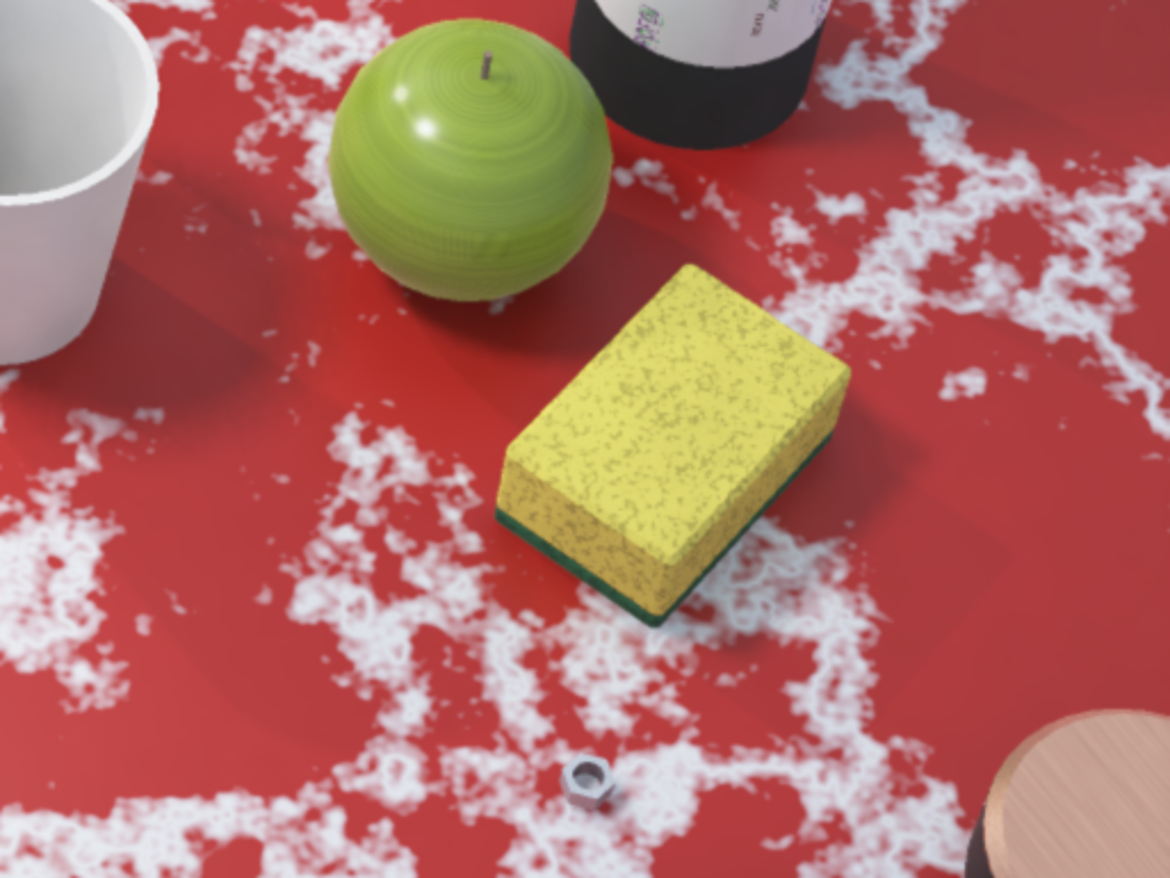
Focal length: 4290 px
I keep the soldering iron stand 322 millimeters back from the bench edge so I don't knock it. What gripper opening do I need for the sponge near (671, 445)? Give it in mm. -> 66 millimeters
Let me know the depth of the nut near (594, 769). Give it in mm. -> 1179 millimeters
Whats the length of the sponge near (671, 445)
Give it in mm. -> 96 millimeters
